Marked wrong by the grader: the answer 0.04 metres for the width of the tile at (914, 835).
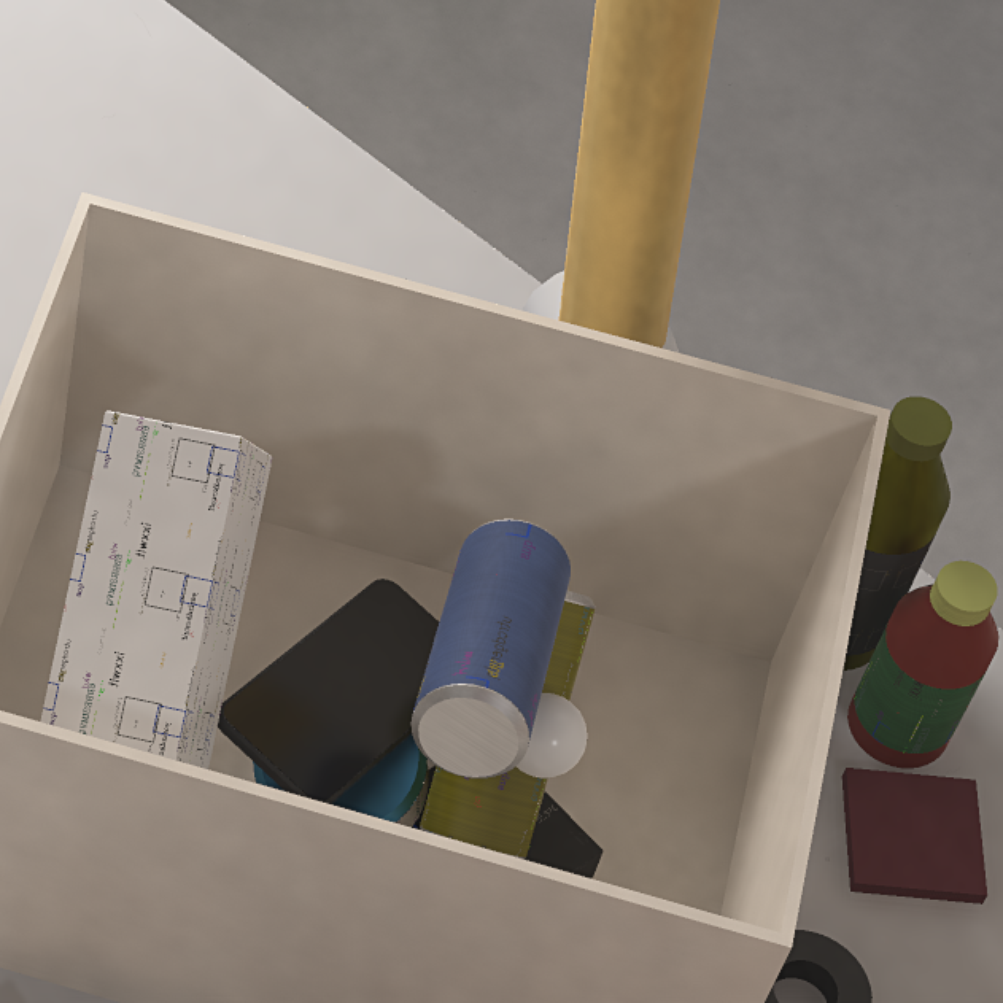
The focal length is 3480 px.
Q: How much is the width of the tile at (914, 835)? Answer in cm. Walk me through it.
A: Depth ~ 175.9 cm
Endpoints: (846, 829), (982, 842)
Apparent span = sqrt((982 - 846)**2 + (842 - 829)**2) = 137 px
Physical span = depth * apparent span / focal length = 175.9 * 137 / 3480 = 6.9 cm
